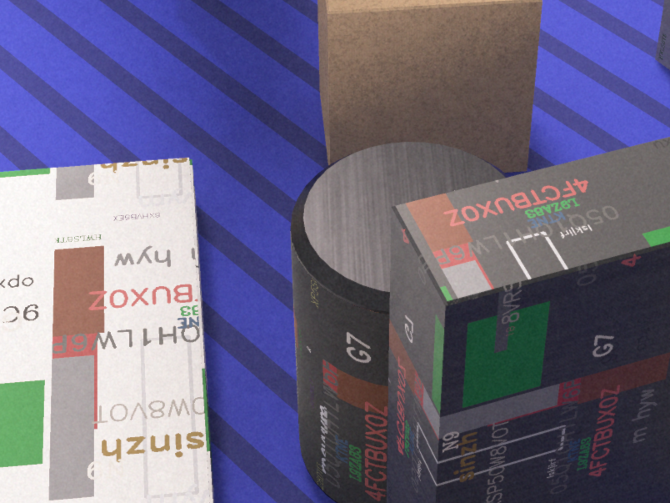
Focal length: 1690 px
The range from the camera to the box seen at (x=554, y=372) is 17 in.
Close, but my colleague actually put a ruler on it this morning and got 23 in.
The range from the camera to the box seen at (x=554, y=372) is 23 in.
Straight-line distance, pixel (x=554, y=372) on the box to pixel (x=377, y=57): 12 in.
